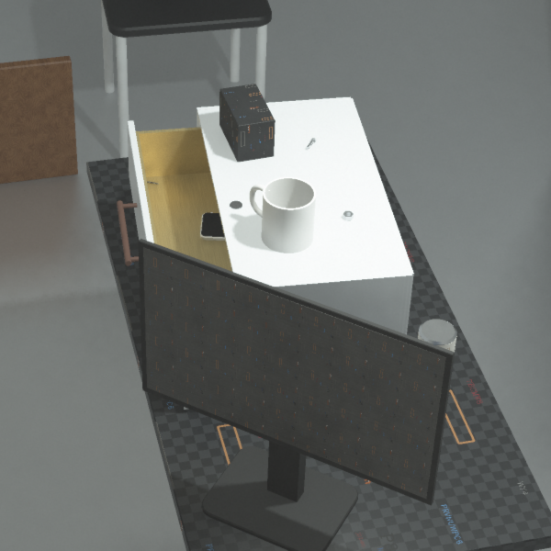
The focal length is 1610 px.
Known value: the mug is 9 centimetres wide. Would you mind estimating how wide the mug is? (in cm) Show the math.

Actual size = 9.0 cm (given)
So the width is 9.0 cm.
